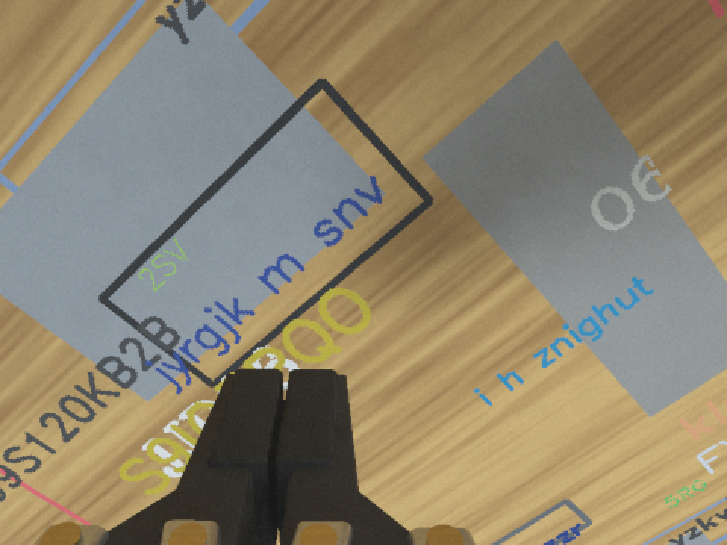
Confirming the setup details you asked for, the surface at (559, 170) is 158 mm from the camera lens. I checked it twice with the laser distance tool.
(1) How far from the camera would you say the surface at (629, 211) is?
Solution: 164 mm.
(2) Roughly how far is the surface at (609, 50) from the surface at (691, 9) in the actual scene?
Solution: 20 mm.
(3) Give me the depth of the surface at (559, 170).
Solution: 158 mm.
